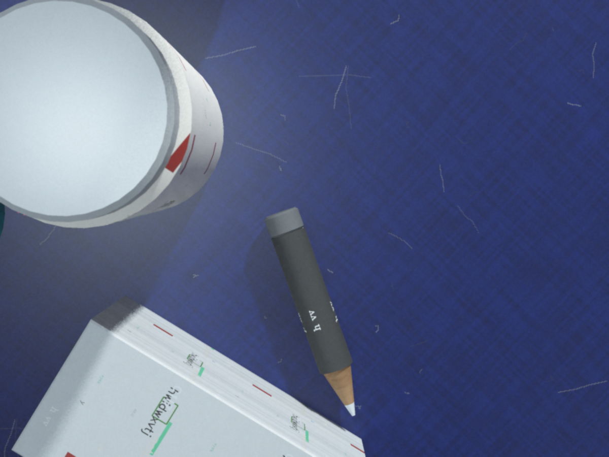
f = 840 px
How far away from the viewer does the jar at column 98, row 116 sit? 25.8 cm.
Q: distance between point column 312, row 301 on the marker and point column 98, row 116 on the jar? 16.1 cm.
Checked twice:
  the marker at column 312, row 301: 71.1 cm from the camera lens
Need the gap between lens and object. 71.1 cm.
